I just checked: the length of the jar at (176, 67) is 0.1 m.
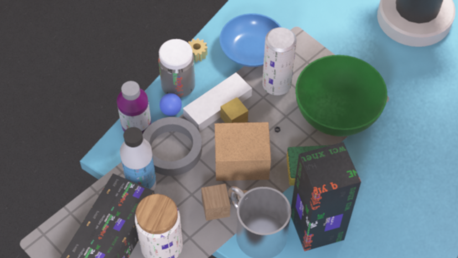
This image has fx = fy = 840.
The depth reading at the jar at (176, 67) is 1.4 m.
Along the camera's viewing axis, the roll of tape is 1.4 m out.
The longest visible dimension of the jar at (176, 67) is 0.1 m.
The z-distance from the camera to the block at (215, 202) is 1.3 m.
